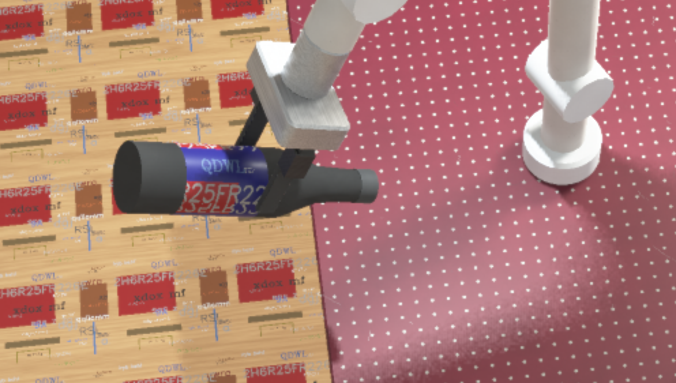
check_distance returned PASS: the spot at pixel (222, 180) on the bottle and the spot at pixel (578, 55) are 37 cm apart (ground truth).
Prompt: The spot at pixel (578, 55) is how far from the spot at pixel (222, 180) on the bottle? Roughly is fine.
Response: I get 37 cm.

